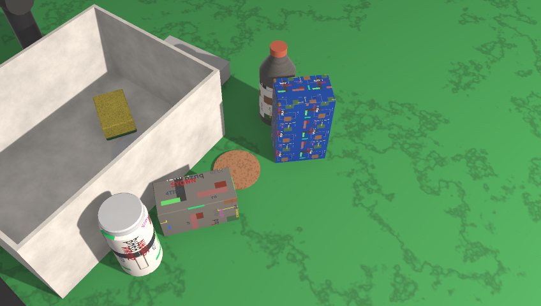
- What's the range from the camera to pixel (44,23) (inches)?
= 43.4
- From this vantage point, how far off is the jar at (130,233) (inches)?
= 24.9
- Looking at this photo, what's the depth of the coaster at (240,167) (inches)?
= 33.9
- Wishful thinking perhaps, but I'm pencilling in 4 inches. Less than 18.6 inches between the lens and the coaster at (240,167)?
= no
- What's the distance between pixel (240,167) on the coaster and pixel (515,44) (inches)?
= 28.6
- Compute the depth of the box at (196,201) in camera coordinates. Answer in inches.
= 29.1
